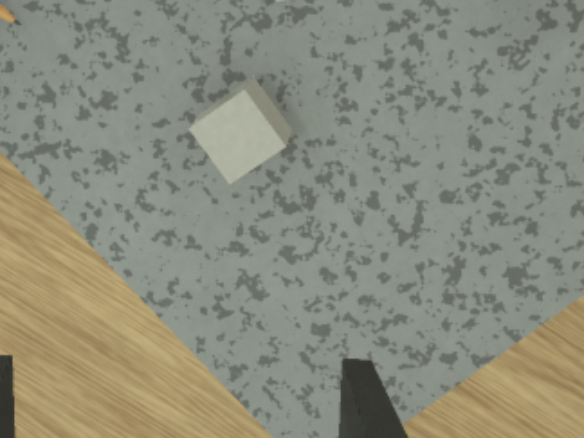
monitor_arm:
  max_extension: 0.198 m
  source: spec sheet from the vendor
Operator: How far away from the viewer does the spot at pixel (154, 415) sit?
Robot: 0.562 m
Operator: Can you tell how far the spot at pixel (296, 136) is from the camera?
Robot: 0.496 m
